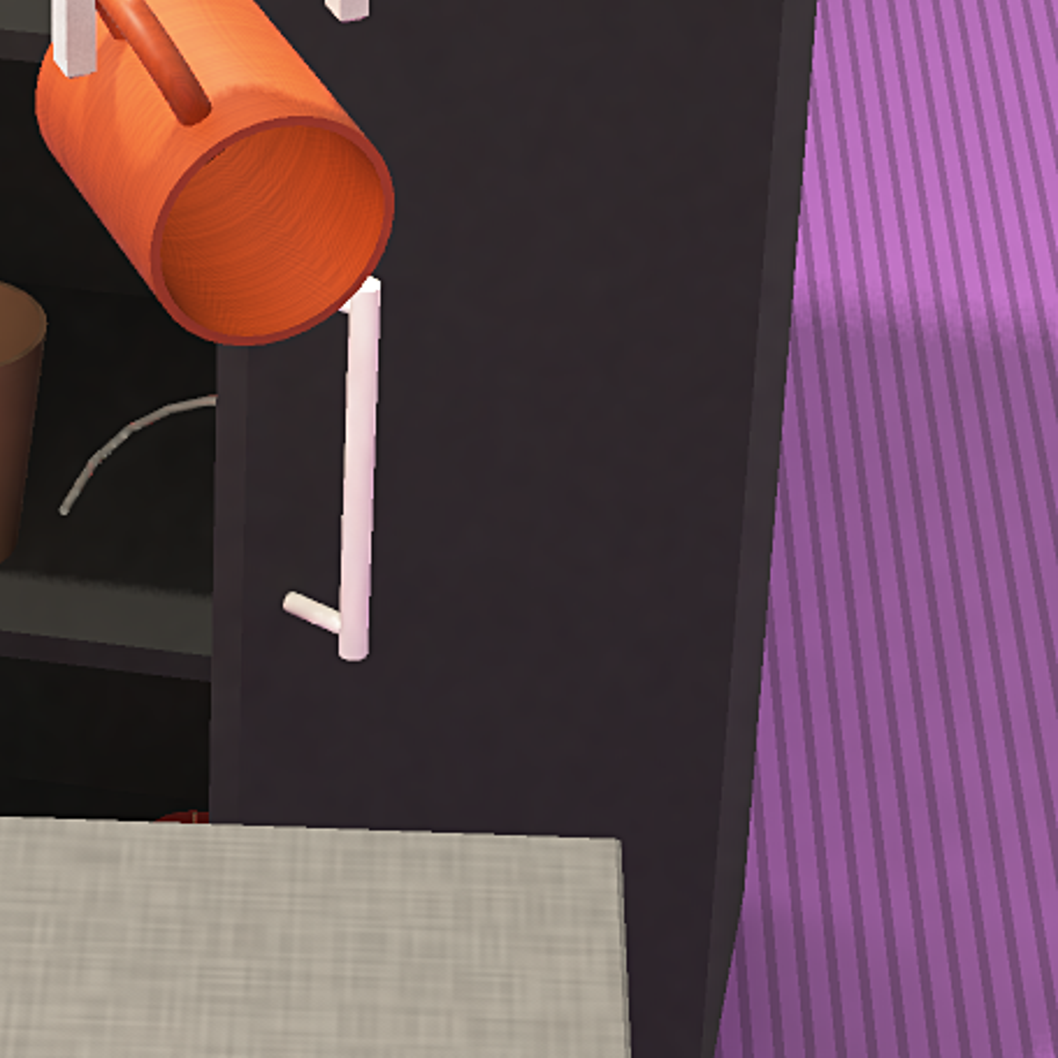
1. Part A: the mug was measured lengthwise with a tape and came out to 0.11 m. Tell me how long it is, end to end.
0.11 m.
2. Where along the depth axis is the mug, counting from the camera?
1.54 m.
